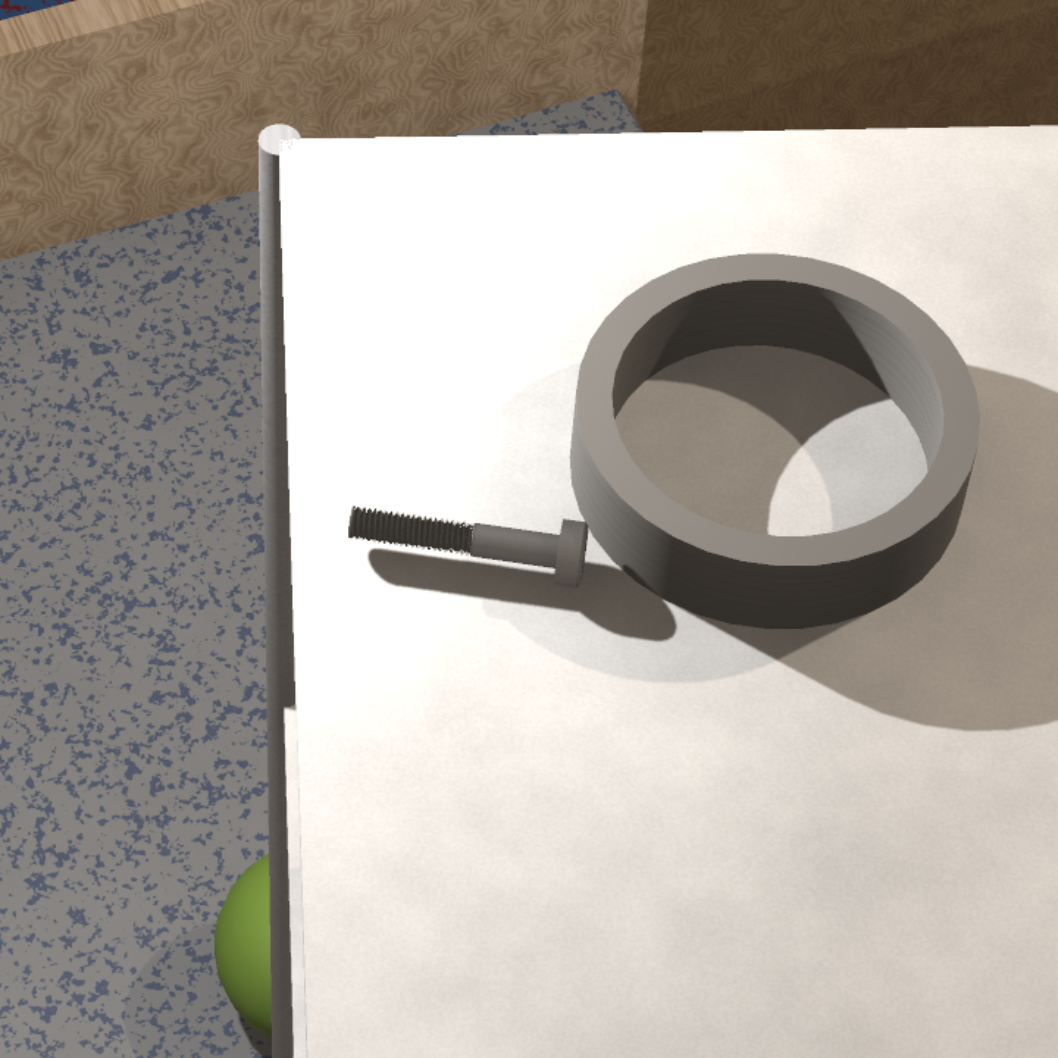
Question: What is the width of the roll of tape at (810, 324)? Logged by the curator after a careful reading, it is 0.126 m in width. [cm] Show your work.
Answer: True span = 12.6 cm (your figure)
There's nothing to calculate: the width is 12.6 cm.
